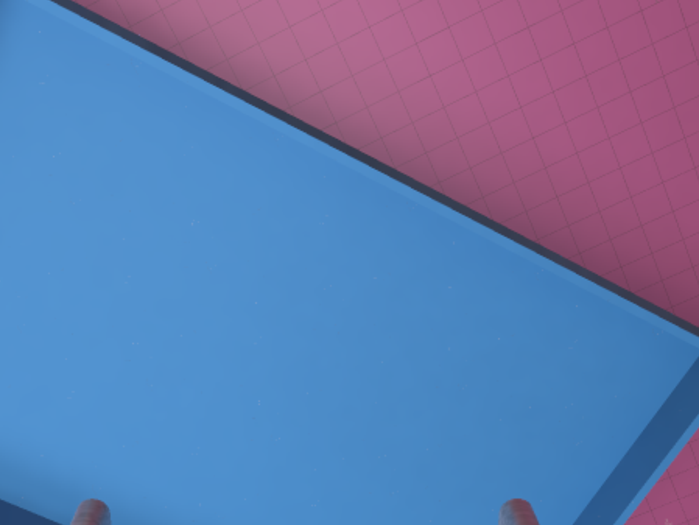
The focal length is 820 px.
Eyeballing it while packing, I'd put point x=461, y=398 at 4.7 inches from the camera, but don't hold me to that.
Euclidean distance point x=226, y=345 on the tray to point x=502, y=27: 6 inches
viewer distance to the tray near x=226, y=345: 12.3 inches
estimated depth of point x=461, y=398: 12.9 inches
